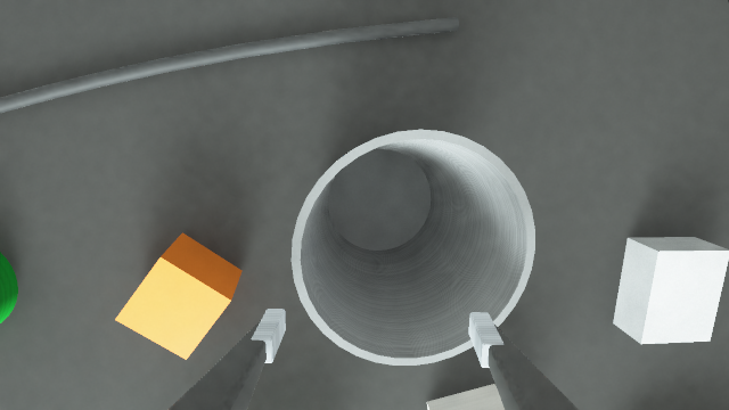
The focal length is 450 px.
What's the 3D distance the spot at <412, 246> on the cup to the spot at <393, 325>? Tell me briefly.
About 6 centimetres, straight-line.
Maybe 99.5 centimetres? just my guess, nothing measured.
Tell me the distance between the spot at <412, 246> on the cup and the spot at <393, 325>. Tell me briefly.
Roughly 6 centimetres.
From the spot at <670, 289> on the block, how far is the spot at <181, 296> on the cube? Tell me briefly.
The distance is about 24.8 centimetres.
